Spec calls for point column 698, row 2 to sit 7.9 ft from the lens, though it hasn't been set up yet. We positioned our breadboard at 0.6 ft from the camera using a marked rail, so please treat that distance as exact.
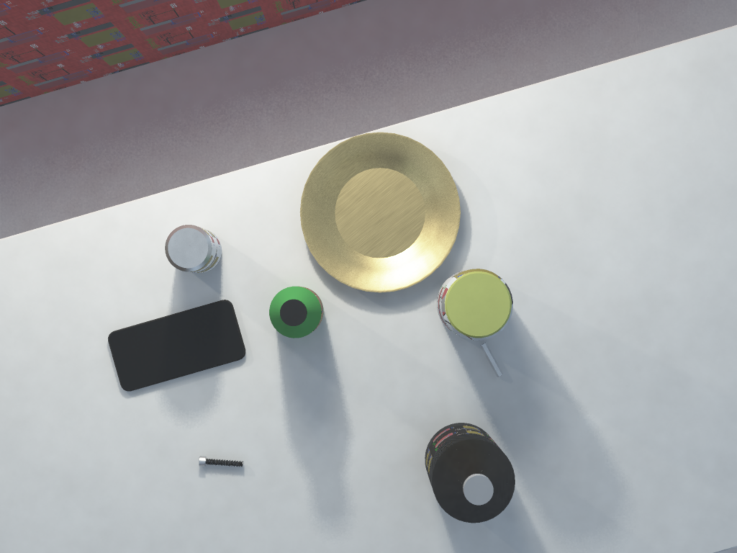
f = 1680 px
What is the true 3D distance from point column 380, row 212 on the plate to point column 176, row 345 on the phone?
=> approx. 1 ft
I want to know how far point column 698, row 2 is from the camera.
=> approx. 9.3 ft
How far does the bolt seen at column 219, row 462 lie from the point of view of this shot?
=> approx. 6.6 ft
